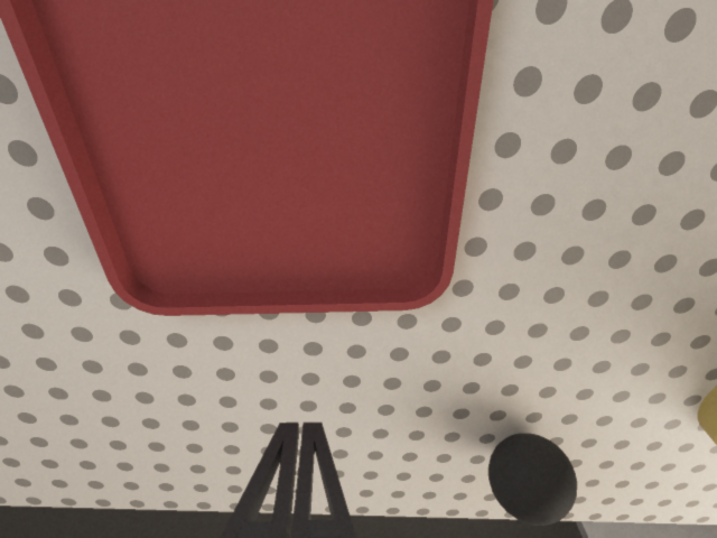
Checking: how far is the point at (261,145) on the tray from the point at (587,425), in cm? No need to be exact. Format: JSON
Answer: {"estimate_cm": 29}
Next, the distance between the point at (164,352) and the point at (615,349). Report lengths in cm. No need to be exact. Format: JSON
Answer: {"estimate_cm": 28}
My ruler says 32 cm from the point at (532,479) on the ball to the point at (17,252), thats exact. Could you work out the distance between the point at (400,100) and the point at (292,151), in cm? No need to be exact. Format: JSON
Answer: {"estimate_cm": 5}
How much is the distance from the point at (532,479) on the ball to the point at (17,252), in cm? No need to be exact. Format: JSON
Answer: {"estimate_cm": 32}
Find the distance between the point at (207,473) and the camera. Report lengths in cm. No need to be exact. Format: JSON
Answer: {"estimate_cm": 32}
